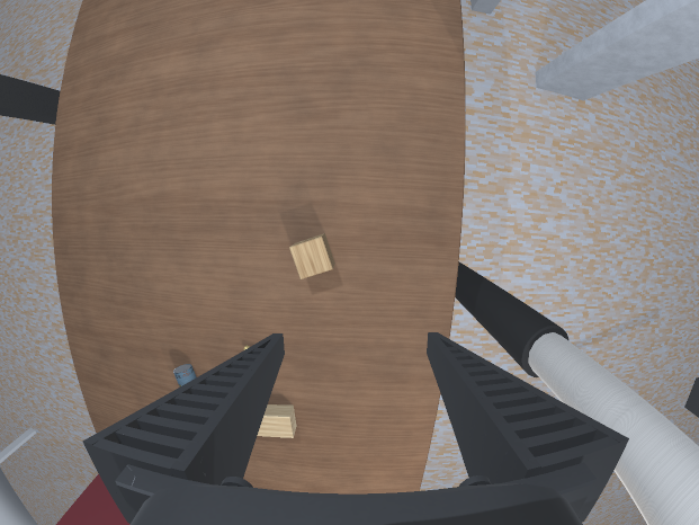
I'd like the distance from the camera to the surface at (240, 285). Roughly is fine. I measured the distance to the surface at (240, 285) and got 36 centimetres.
36 centimetres.
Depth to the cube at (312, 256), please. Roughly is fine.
The depth is 32 centimetres.
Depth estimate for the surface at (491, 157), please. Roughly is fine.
103 centimetres.
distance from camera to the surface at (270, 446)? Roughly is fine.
Depth: 40 centimetres.
